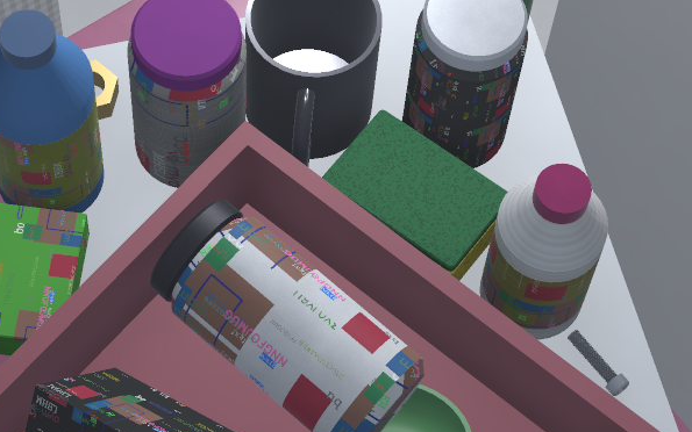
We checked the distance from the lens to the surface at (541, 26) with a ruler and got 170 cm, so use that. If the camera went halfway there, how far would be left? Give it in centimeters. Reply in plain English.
Going by the figure you gave, it's 85 cm.
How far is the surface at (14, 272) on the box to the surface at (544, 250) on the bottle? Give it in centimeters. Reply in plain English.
I get 22.6 cm.
